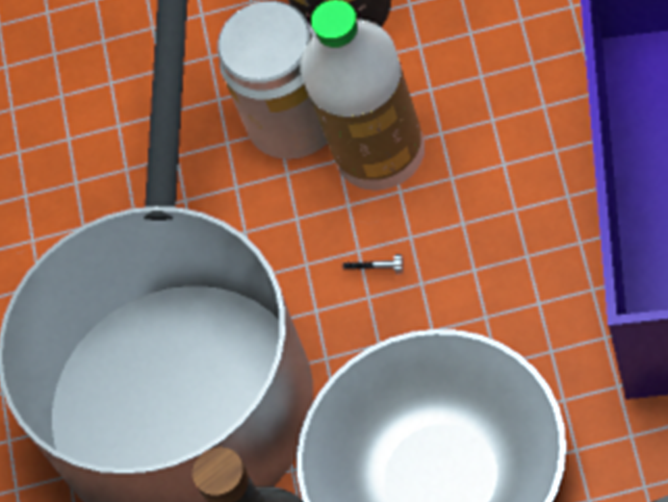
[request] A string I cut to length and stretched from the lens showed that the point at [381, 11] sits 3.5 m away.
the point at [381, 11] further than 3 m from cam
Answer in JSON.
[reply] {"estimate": true}
